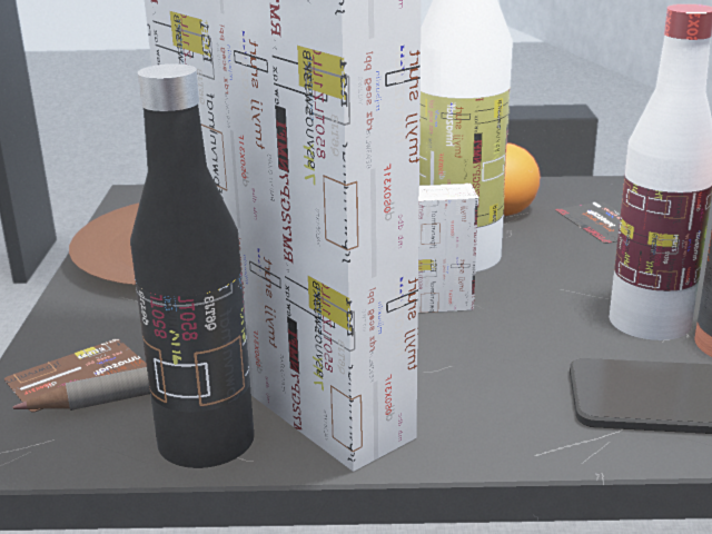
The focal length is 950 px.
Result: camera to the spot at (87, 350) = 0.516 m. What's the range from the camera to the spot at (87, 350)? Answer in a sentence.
The camera is 0.516 m from the spot at (87, 350).
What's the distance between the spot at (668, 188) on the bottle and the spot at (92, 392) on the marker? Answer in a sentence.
It comes to 0.304 m.
